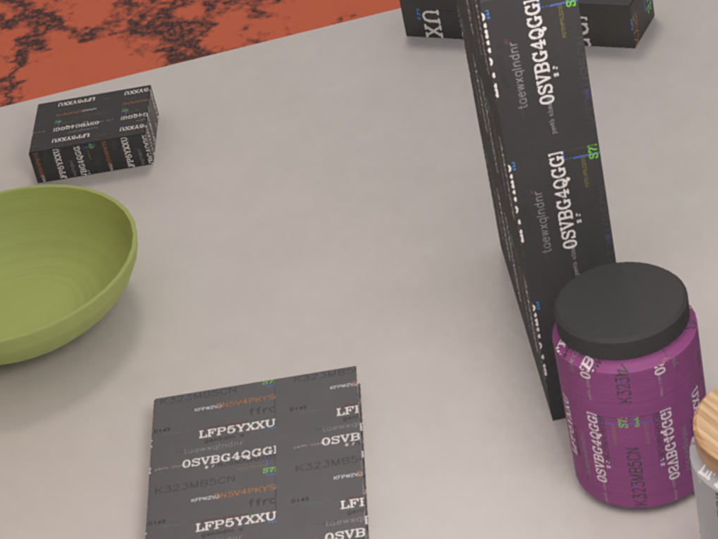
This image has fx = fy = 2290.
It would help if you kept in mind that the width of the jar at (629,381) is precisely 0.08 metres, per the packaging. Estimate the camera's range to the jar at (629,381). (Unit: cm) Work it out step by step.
Actual span ≈ 8.0 cm (from the question)
Edges: (563, 396), (703, 373)
Span in pixels = √((703 - 563)² + (396 - 373)²) = 142 px
Distance = focal length × actual span / span in pixels = 2290 × 8.0 / 142 = 129.0 cm
